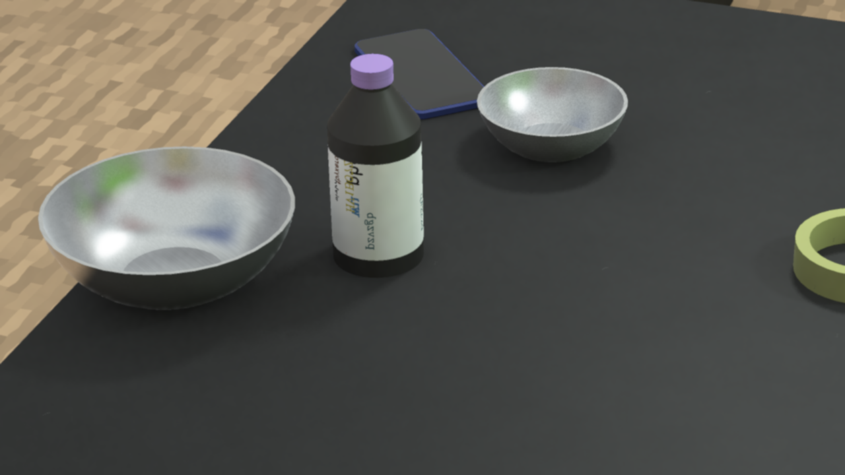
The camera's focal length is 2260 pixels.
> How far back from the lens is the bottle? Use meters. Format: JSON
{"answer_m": 1.61}
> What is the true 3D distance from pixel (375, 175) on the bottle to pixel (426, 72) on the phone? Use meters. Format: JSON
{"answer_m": 0.33}
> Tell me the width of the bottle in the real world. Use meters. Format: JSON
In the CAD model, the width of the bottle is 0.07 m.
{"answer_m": 0.07}
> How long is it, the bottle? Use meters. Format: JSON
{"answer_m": 0.17}
